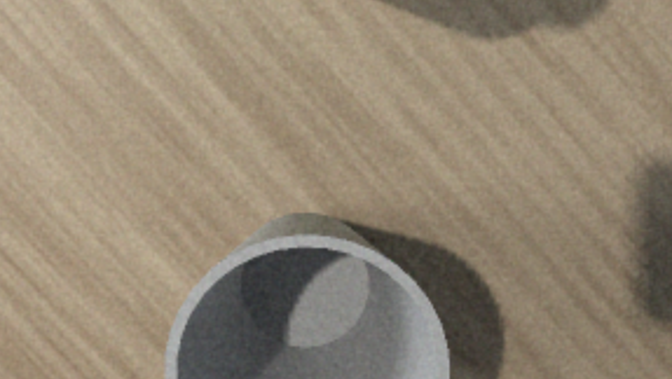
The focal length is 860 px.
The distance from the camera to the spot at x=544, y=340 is 30.4 cm.
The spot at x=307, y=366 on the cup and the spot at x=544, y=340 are 8.4 cm apart.
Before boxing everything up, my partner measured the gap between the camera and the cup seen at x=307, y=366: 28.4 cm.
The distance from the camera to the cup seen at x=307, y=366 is 28.4 cm.
